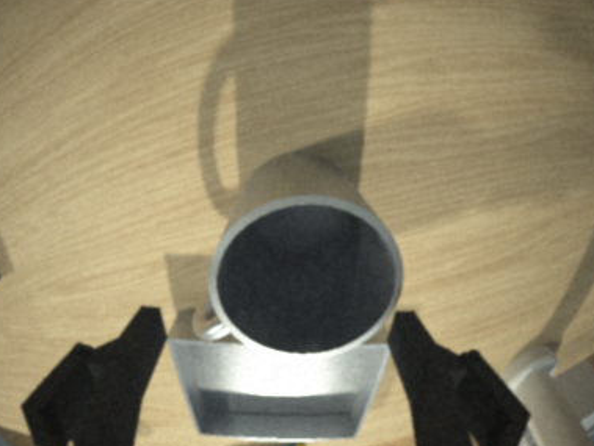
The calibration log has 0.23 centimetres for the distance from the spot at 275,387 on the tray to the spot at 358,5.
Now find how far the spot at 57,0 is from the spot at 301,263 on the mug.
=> 25.1 centimetres
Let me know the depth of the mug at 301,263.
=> 19.3 centimetres
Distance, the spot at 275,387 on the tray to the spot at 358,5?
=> It looks closer to 29.5 centimetres, so I'd double-check that 0.23 centimetres.
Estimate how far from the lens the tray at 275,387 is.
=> 24.7 centimetres
